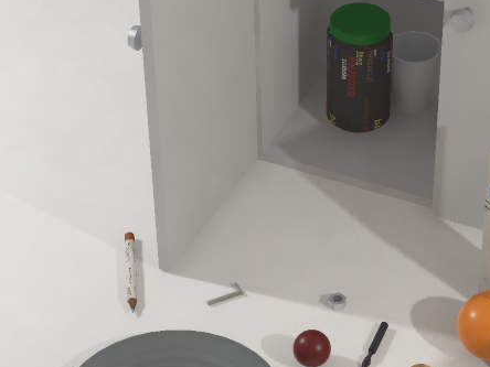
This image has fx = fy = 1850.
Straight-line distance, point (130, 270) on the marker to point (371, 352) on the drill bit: 1 foot.
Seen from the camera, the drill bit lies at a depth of 7 feet.
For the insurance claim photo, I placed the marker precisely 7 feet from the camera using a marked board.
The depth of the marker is 7 feet.
